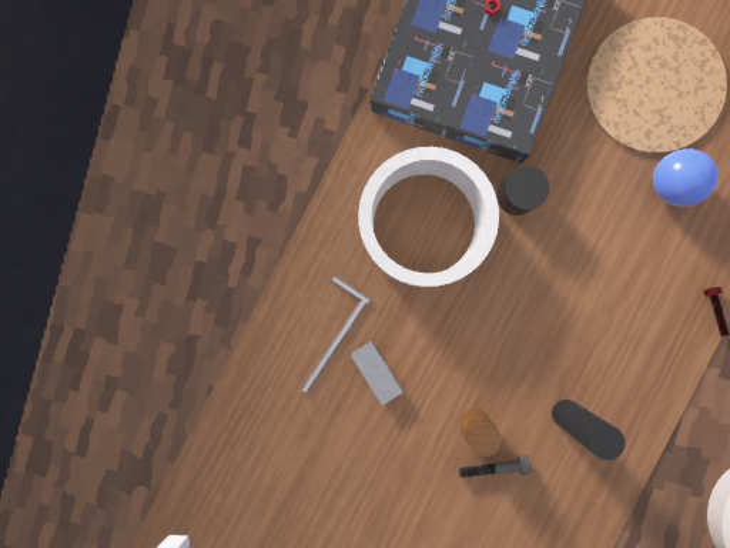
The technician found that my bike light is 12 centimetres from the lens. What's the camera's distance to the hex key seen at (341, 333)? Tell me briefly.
41.3 centimetres.
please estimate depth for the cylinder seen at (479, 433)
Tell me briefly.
Maybe 36.9 centimetres.
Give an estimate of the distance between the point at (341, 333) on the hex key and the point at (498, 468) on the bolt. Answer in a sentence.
I'd say 15 centimetres.
